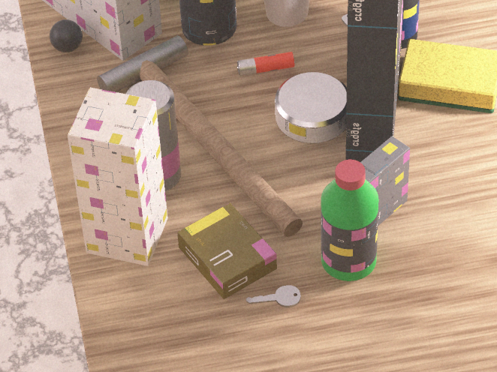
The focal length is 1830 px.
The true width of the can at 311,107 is 0.08 m.
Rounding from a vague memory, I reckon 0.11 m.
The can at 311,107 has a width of 0.08 m.
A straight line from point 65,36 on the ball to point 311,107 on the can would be 0.31 m long.
